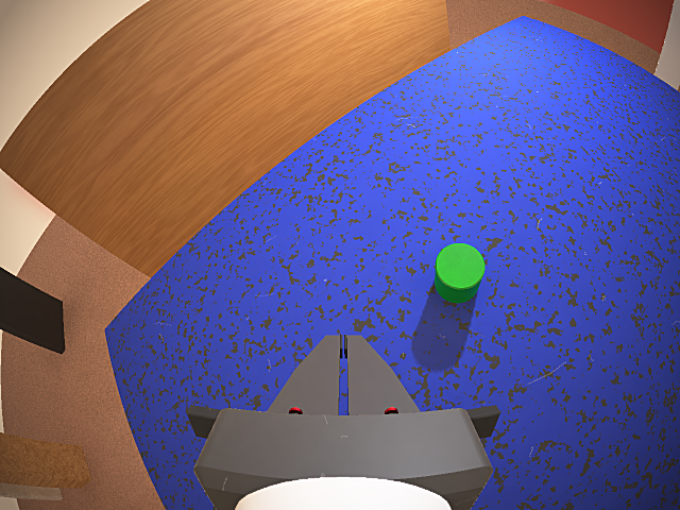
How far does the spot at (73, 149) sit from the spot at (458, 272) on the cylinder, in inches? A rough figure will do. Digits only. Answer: 23
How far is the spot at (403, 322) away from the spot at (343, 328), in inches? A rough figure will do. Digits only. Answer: 2
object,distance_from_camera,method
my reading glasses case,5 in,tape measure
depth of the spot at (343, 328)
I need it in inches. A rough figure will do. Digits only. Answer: 10
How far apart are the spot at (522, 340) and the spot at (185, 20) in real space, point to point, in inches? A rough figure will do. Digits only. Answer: 24
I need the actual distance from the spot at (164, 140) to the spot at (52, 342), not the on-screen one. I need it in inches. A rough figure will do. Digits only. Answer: 98
